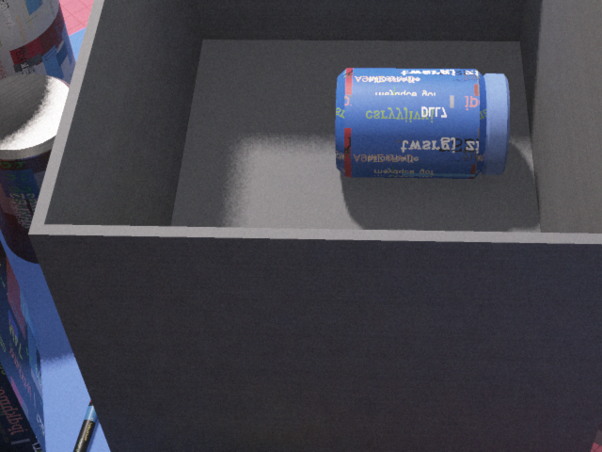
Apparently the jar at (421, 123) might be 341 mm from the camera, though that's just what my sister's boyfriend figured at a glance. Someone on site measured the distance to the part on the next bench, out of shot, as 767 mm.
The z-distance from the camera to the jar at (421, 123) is 697 mm.
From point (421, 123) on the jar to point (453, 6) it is 159 mm.
